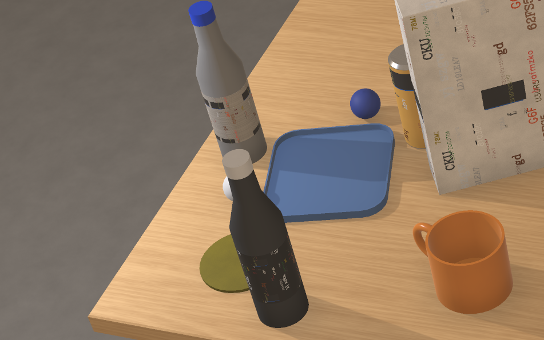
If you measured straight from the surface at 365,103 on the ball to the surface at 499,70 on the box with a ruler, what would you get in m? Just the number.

0.26

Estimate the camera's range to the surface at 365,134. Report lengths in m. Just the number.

1.96

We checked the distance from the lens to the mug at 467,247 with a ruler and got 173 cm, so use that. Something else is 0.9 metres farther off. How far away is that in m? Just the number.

2.63

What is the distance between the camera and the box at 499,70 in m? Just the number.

1.73

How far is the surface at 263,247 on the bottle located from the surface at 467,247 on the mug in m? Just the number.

0.24

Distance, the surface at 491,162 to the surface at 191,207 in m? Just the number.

0.38

